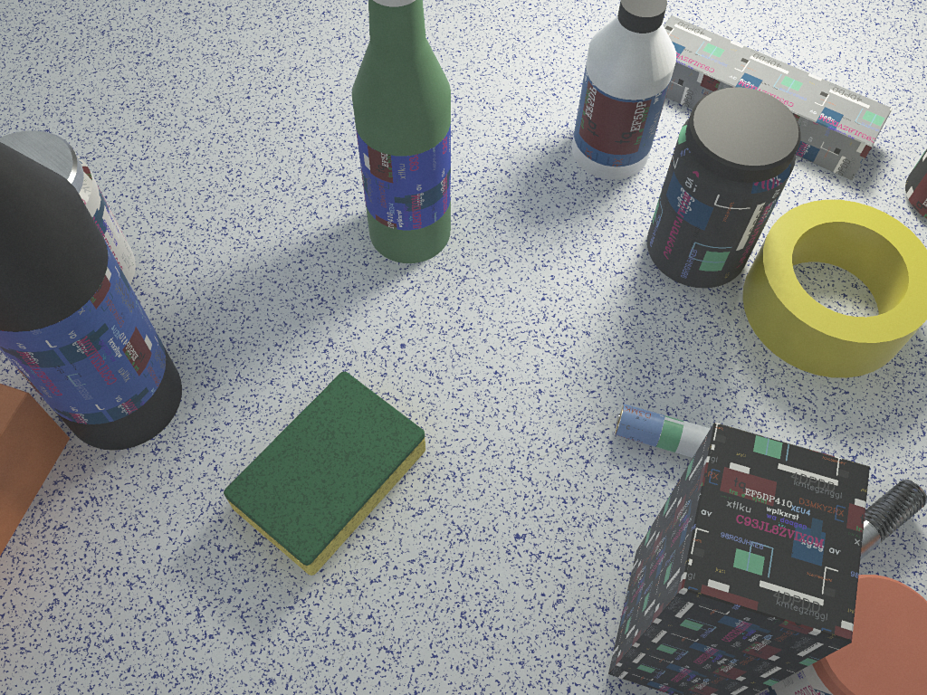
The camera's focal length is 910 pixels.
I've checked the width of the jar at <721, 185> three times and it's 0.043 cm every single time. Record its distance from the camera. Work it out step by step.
0.043 cm can't be right, so I'll go by the picture.
Real size ~ 7.1 cm
Opposite edges: (670, 162), (771, 212)
Size in the image = sqrt((771 - 670)**2 + (212 - 162)**2) = 113 px
Depth = focal length * real size / size in the image = 910 * 7.1 / 113 = 57.2 cm
